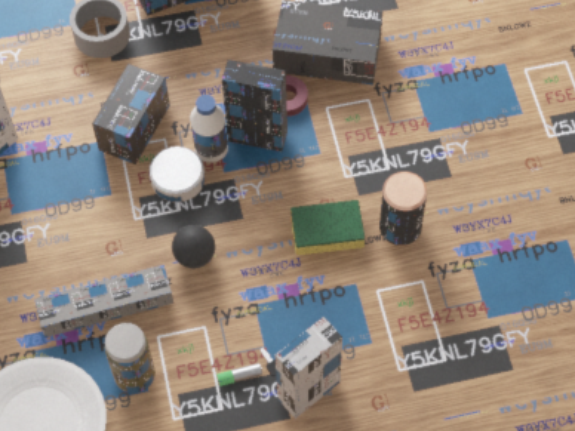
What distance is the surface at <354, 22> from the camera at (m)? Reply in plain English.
In camera coordinates, the surface at <354, 22> has a depth of 2.26 m.
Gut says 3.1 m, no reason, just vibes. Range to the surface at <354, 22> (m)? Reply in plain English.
Along the camera's viewing axis, the surface at <354, 22> is 2.26 m out.
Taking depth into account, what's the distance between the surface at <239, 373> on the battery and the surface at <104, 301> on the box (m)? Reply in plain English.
The segment joining the surface at <239, 373> on the battery and the surface at <104, 301> on the box has a length of 0.23 m.
